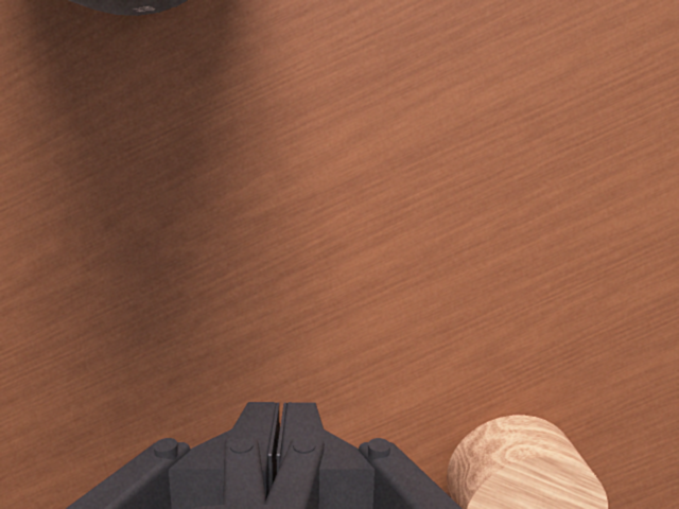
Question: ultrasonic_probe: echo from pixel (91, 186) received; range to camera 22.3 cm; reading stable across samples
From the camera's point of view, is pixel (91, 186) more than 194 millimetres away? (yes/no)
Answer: yes

